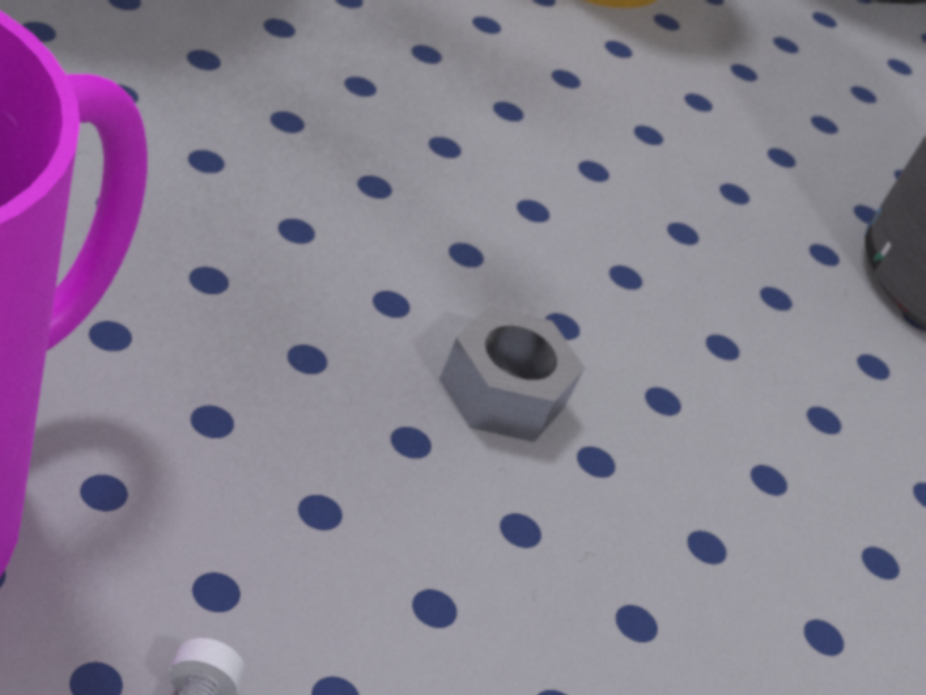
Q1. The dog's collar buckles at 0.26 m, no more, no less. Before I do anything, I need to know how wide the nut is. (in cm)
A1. approximately 3.5cm

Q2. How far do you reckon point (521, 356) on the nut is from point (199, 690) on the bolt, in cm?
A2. approximately 15.1cm

